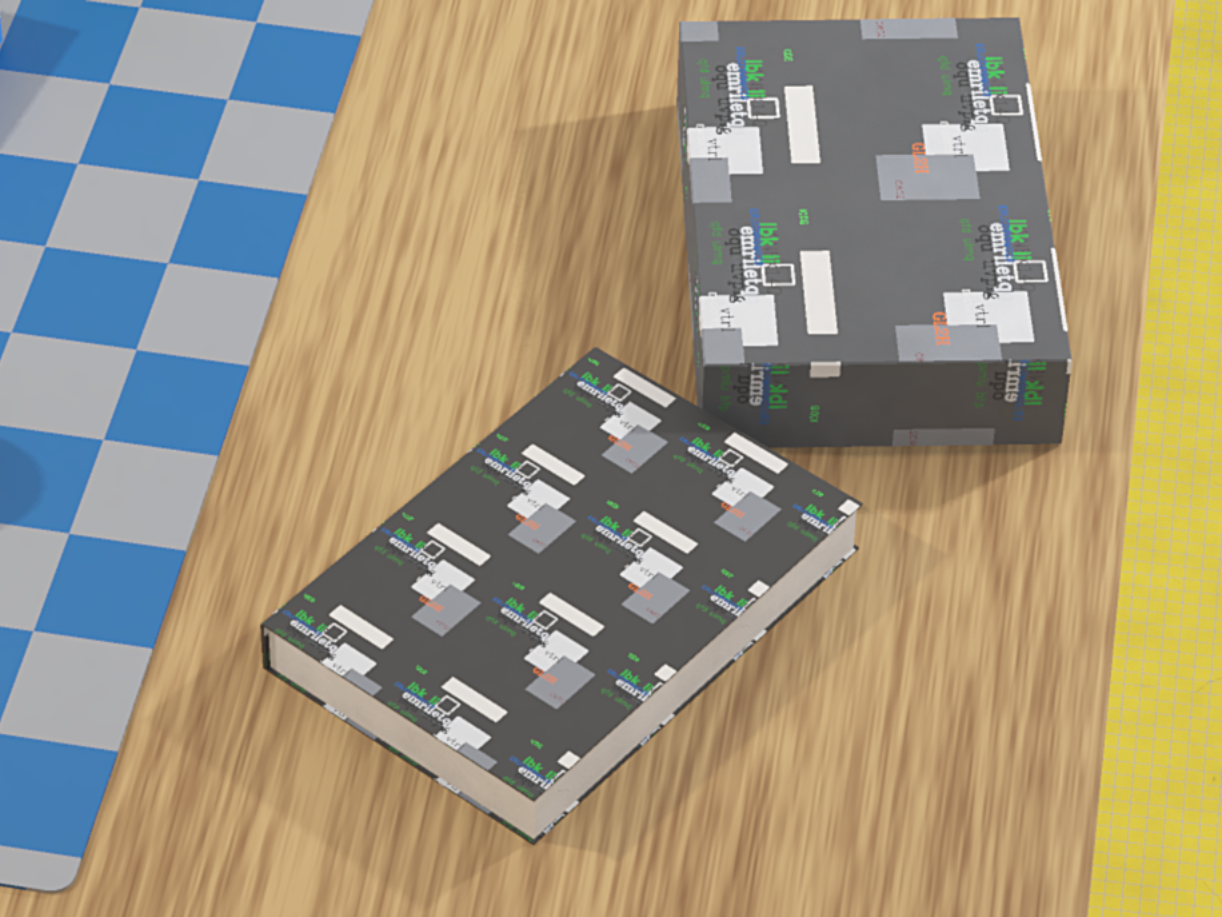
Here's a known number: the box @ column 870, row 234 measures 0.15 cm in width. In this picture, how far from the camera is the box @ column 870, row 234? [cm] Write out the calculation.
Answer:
0.15 cm can't be right, so I'll go by the picture.
Physical size ≈ 15.1 cm
Edge pixels: (686, 235), (1052, 230)
Size in the image = √((1052 - 686)² + (235 - 230)²) = 366 px
Focal length ≈ 4510 px
Depth = focal length · physical size / size in the image = 4510 · 15.1 / 366 = 186.1 cm
